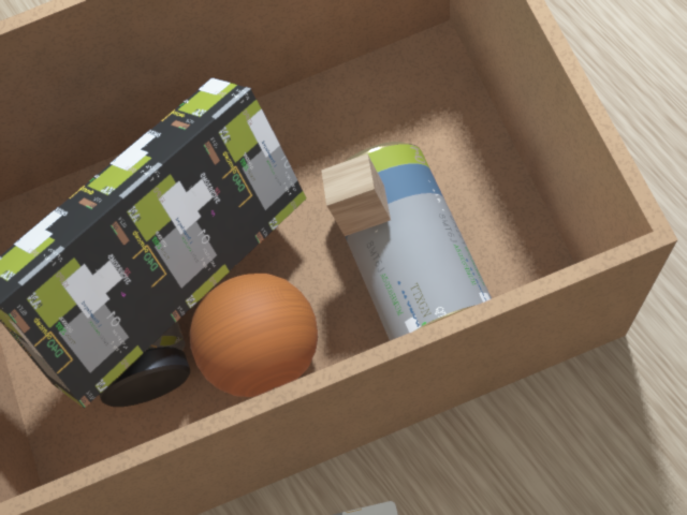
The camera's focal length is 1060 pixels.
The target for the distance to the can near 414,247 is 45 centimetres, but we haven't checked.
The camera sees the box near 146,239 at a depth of 59 centimetres.
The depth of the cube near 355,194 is 60 centimetres.
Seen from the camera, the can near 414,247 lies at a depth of 62 centimetres.
